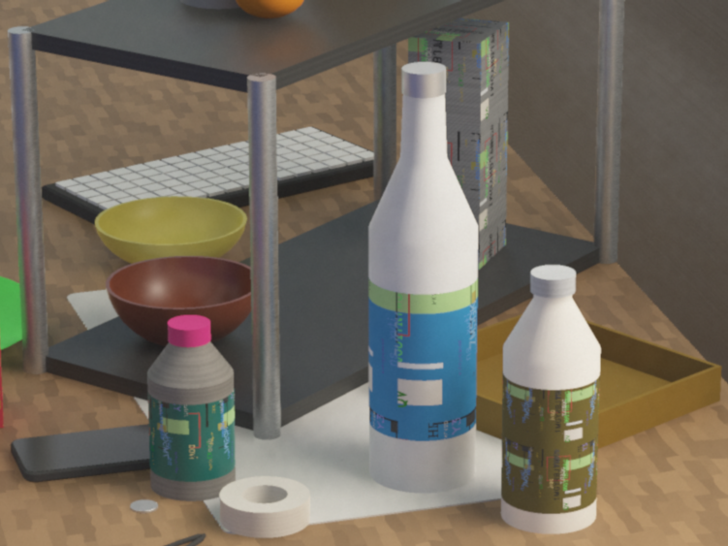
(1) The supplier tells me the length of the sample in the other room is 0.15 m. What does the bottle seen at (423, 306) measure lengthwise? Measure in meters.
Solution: 0.31 m
